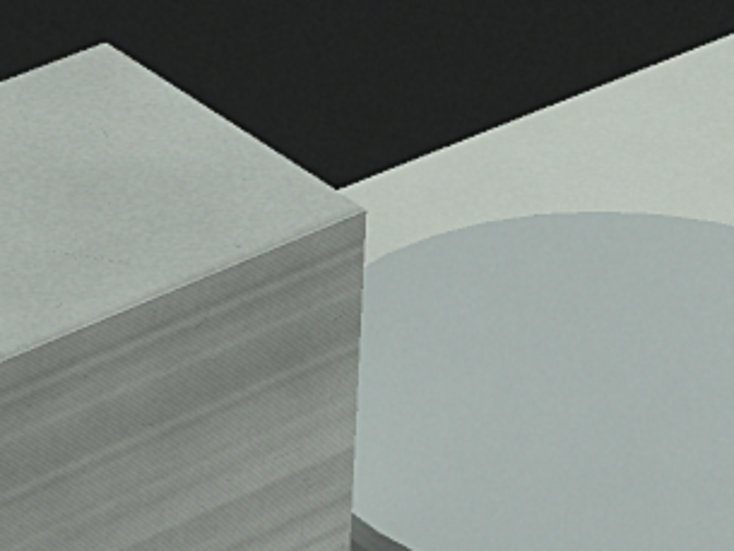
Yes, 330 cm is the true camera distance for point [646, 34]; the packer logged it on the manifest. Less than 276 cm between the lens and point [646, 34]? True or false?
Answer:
false
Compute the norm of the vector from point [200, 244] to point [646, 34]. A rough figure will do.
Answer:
roughly 249 cm
